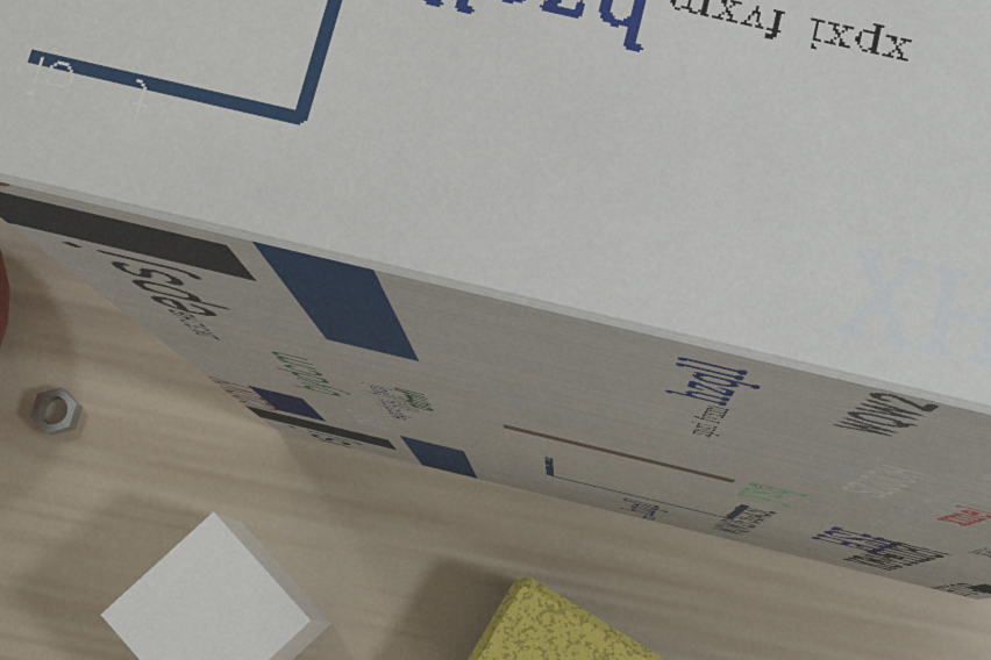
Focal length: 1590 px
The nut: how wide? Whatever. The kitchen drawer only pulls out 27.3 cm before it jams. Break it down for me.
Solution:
Distance from the camera ≈ 36.7 cm
Edges: (38, 393), (73, 429)
Span in pixels = sqrt((73 - 38)^2 + (429 - 393)^2) = 50 px
True span = distance from the camera * span in pixels / focal length = 36.7 * 50 / 1590 = 1.2 cm
